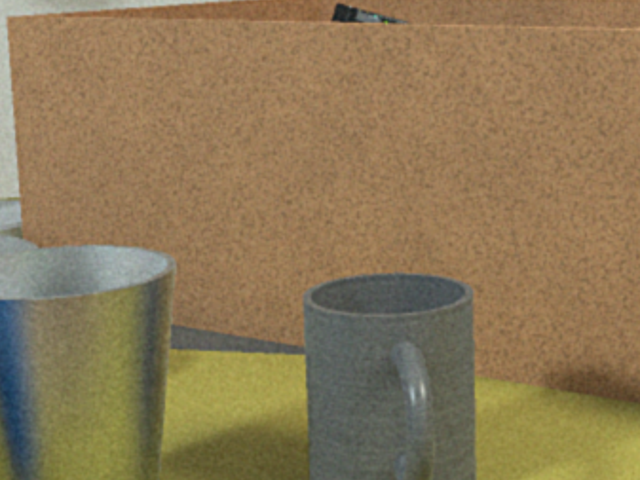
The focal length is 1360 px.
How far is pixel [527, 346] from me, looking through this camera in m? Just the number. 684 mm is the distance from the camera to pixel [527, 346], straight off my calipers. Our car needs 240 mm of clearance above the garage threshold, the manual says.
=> 0.684
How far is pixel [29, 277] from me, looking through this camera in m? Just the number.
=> 0.569
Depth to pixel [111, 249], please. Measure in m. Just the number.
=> 0.571
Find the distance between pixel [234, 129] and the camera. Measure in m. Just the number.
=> 0.771
